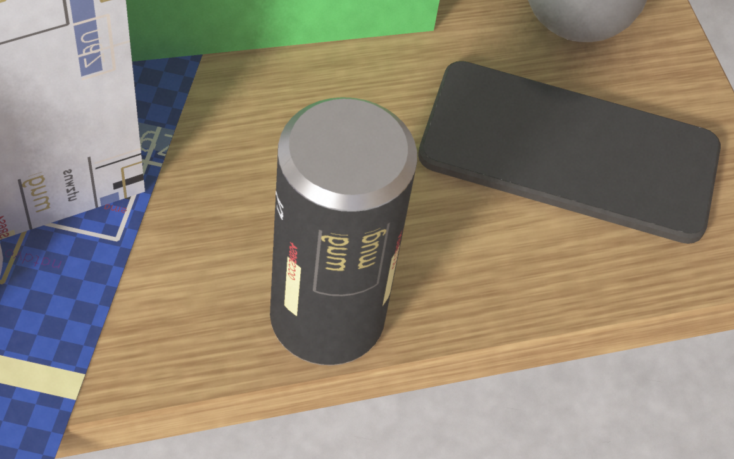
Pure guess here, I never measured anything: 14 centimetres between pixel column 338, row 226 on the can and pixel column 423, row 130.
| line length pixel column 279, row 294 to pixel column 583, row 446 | 104.5 centimetres |
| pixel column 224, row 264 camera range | 61.1 centimetres |
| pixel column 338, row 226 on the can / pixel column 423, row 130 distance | 18.9 centimetres |
